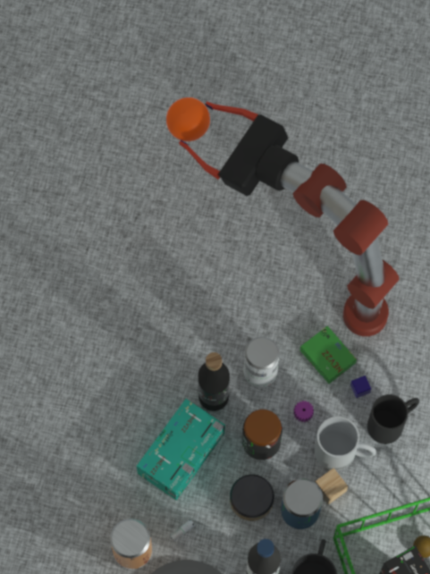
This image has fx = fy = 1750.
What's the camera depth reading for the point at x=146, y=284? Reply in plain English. Looks like 3.51 m.
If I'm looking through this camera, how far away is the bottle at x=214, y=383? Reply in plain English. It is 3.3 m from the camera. That's 3.3 m.
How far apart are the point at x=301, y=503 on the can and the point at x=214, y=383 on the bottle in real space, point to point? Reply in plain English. 0.28 m
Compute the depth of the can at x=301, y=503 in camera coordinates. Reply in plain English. 3.27 m from the camera.
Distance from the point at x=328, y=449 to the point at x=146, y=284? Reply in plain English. I get 0.5 m.
